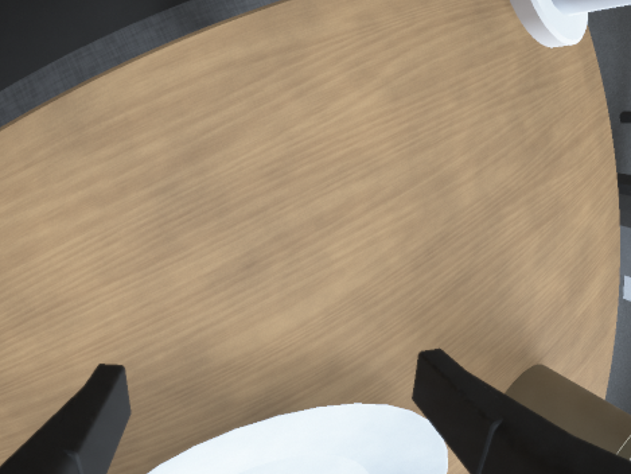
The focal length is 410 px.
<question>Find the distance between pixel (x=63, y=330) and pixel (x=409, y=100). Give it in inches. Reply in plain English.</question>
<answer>The distance from pixel (x=63, y=330) to pixel (x=409, y=100) is 8.1 inches.</answer>
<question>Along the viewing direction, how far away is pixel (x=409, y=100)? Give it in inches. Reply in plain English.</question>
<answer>The depth of pixel (x=409, y=100) is 7.9 inches.</answer>
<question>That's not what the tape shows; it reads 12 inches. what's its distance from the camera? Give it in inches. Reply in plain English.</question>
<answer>Seen from the camera, pixel (x=409, y=100) lies at a depth of 12 inches.</answer>
